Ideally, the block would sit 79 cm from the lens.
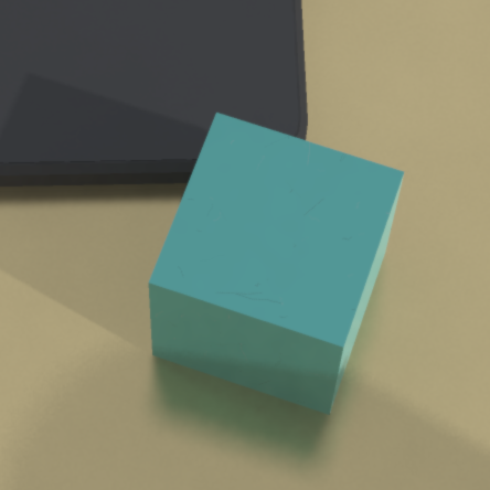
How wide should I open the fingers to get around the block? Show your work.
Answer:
Distance from the camera ≈ 32.4 cm
Endpoints: (171, 227), (370, 294)
Span in the image = √((370 − 171)² + (294 − 227)²) = 210 px
Focal length ≈ 1830 px
True span = distance from the camera × span in the image ÷ focal length = 32.4 × 210 ÷ 1830 = 3.7 cm
